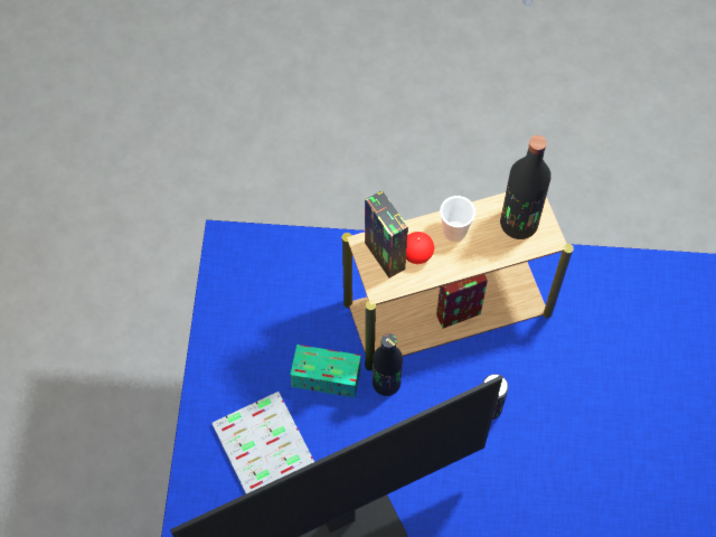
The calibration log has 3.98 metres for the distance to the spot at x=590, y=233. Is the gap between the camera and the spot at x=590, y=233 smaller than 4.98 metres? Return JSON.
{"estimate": true}
